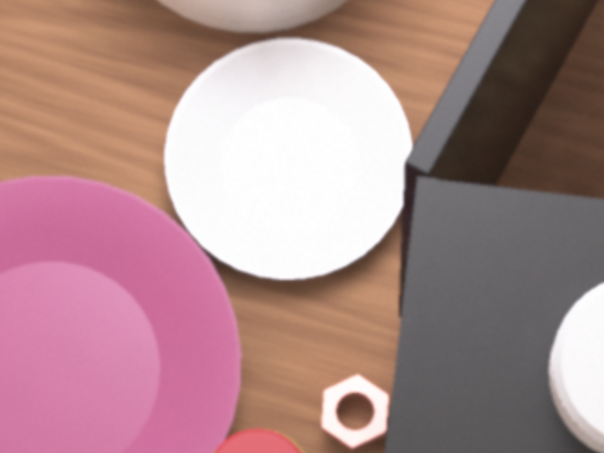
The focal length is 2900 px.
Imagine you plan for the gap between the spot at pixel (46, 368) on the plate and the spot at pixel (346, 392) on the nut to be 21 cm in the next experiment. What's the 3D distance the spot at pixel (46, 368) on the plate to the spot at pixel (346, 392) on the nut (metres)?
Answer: approximately 0.19 m
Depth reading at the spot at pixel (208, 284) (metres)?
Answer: approximately 1.8 m
